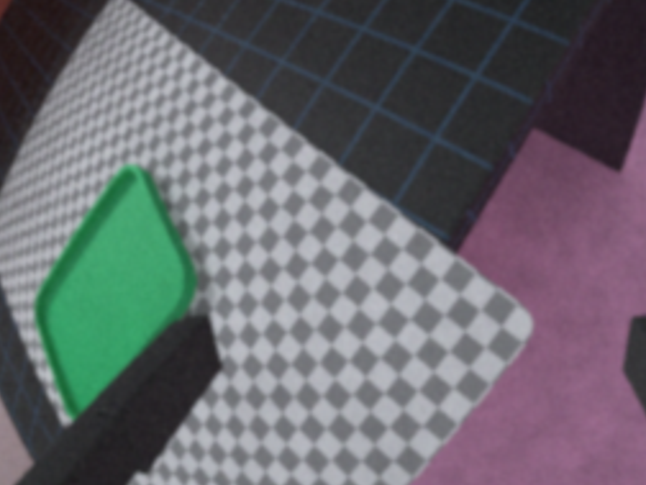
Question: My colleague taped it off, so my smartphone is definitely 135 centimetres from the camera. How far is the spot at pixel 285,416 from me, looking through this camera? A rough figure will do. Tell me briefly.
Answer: Relative to the camera, the spot at pixel 285,416 sits at a depth of 23 centimetres.

